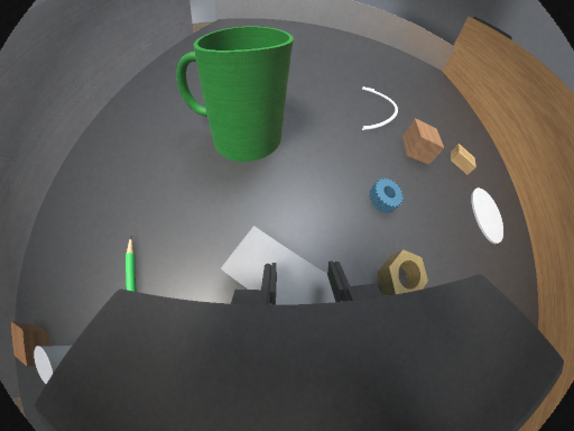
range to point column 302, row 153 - 21.1 cm
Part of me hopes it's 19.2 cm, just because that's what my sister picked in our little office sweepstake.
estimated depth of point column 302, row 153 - 21.1 cm
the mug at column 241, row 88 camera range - 12.3 cm
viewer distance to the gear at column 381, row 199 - 17.9 cm
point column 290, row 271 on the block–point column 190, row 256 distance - 8.6 cm
